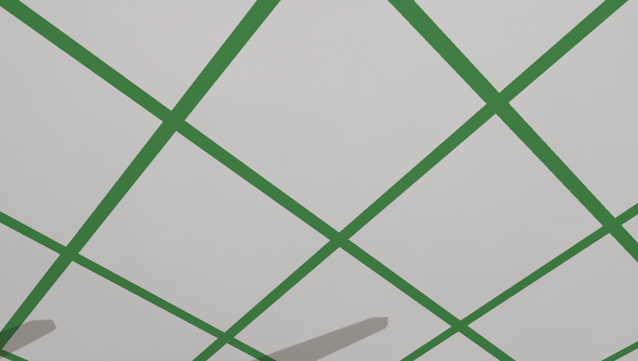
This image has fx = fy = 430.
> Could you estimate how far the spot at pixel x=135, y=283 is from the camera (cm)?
13.6 cm
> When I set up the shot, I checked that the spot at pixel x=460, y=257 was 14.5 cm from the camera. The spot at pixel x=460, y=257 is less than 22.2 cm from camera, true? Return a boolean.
True
